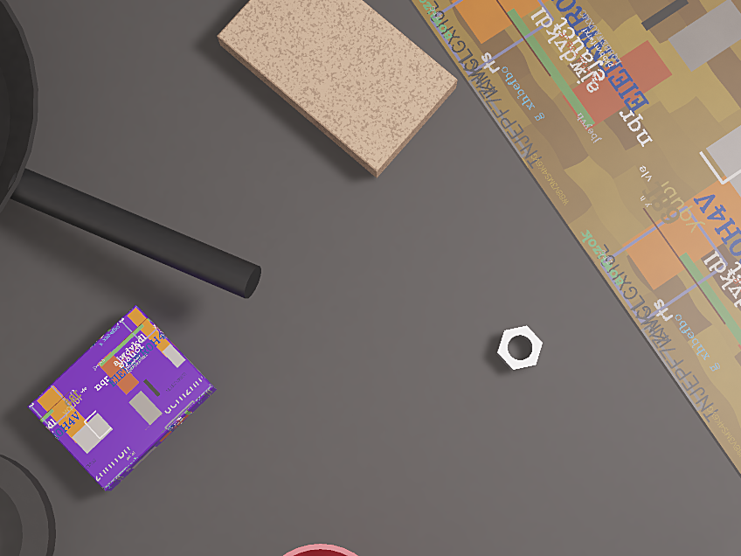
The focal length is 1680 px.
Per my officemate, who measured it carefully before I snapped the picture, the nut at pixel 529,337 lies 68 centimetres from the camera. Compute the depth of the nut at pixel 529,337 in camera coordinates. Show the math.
Depth = 68.0 cm, as given
There's nothing to calculate: the depth is 68.0 cm.
